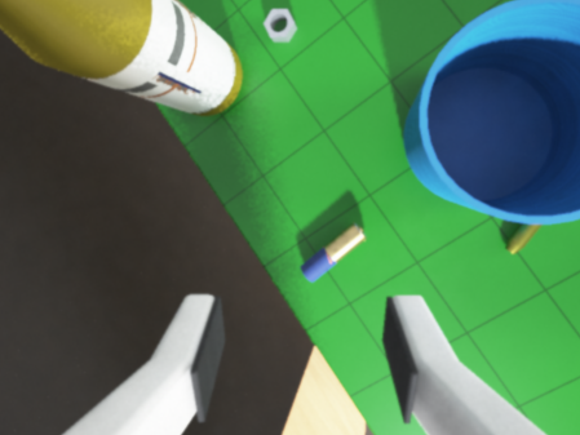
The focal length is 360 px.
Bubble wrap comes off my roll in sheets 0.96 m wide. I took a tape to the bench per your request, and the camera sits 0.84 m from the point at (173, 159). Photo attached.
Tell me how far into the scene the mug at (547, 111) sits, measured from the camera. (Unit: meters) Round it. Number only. 0.18
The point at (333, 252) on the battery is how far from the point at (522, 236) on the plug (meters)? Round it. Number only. 0.1
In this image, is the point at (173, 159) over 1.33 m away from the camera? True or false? False
